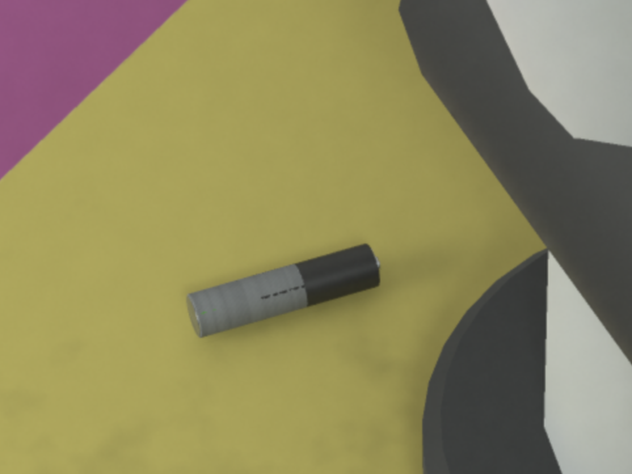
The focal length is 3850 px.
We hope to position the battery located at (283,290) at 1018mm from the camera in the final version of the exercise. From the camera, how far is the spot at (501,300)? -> It's about 844mm away.
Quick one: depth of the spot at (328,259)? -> Close to 886mm.
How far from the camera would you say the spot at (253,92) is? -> Looks like 936mm.
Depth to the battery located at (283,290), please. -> About 881mm.
